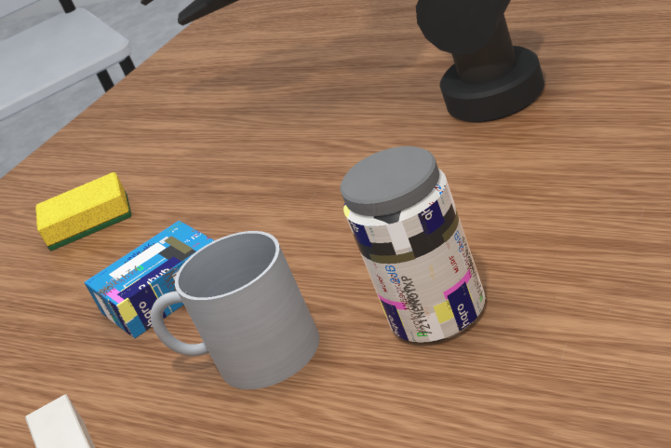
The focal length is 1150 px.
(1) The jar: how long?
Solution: 15.7 cm.
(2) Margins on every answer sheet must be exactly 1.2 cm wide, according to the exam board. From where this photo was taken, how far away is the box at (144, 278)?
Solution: 105.8 cm.
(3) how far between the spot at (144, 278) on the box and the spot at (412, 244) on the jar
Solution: 31.9 cm.
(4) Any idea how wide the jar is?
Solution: 8 cm.
